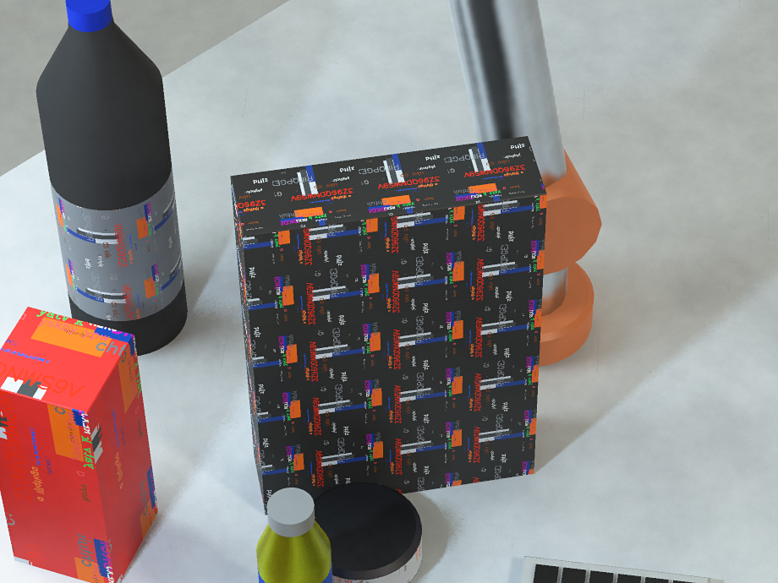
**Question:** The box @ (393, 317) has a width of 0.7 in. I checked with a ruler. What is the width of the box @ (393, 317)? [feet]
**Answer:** I think there's been a mix-up: it looks like 0.7 feet, not 0.7 in.

